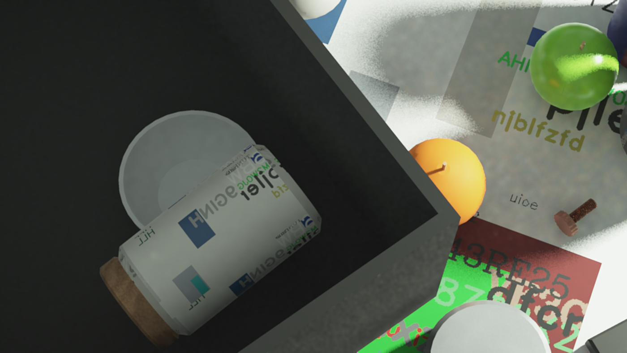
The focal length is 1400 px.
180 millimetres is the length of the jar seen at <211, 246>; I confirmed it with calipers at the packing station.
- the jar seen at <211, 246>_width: 97 millimetres.
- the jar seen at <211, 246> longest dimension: 180 millimetres.
